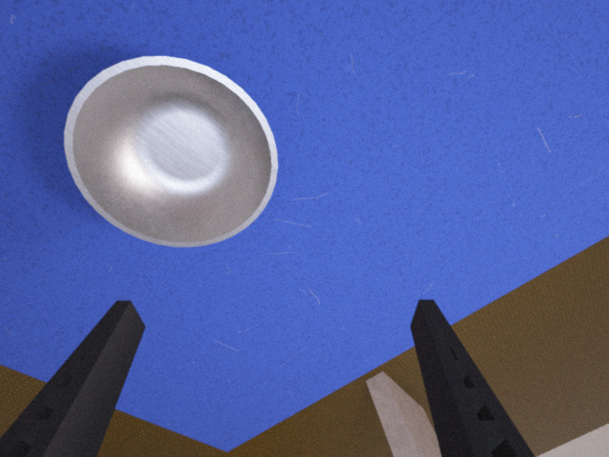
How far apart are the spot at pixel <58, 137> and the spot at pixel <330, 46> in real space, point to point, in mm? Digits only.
140
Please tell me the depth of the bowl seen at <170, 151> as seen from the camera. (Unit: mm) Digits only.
172
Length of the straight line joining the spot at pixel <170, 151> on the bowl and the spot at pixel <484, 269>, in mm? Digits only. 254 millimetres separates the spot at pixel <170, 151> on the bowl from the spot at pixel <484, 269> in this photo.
254
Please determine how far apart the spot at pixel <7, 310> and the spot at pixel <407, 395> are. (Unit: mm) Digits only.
2306
